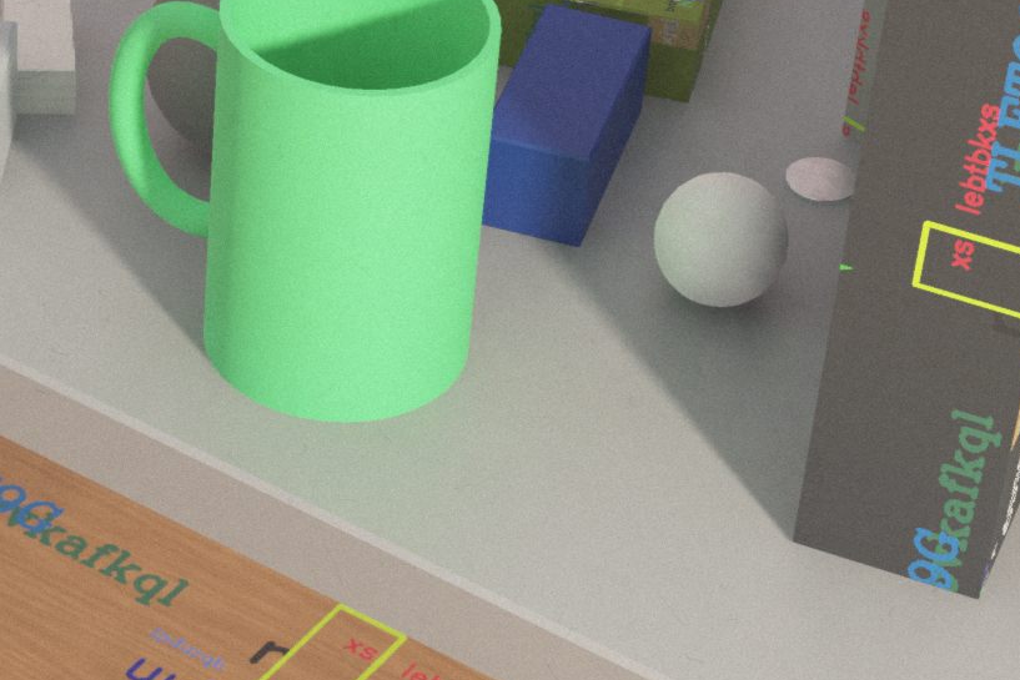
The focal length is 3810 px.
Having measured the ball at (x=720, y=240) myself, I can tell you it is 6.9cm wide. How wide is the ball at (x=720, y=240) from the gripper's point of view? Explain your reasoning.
Actual span ≈ 6.9 cm (as stated)
So the width is 6.9 cm.
